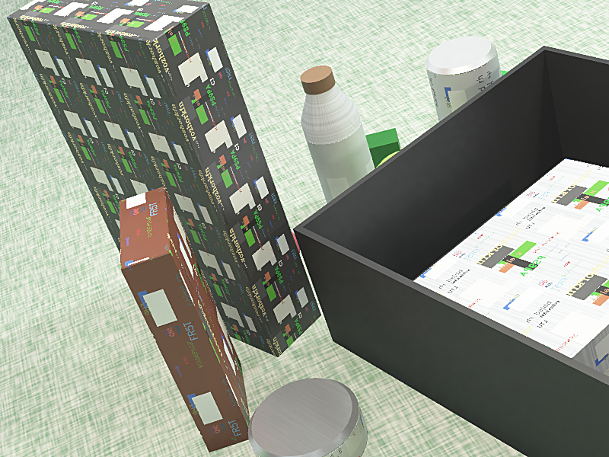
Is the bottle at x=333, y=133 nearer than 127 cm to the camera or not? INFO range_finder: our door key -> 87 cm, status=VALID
yep
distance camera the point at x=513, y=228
85 cm
